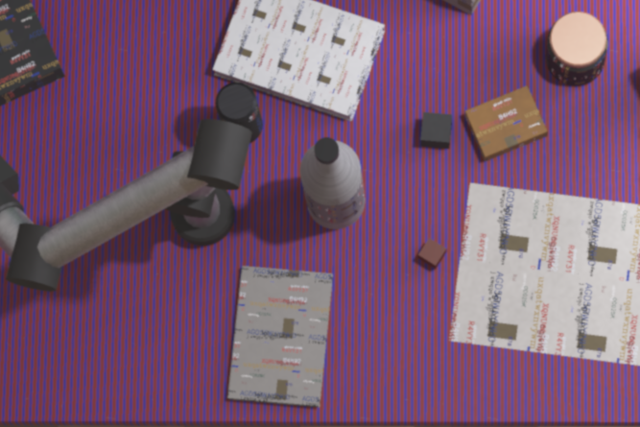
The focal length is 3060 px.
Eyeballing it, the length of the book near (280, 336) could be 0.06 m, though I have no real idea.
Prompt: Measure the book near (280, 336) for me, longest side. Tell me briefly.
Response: Along its longest axis, the book near (280, 336) measures 0.17 m.

